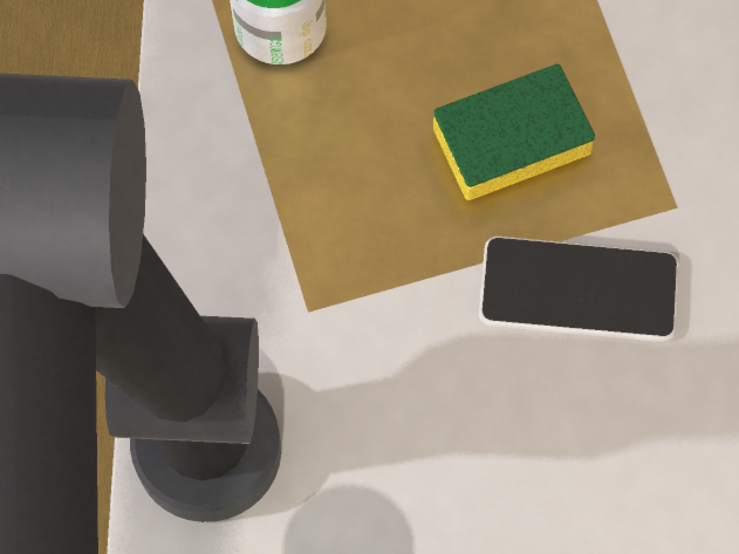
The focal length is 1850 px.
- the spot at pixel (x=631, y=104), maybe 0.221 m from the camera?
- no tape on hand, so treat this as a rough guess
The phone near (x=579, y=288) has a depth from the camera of 1.337 m.
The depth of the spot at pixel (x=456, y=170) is 1.365 m.
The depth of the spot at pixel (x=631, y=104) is 1.4 m.
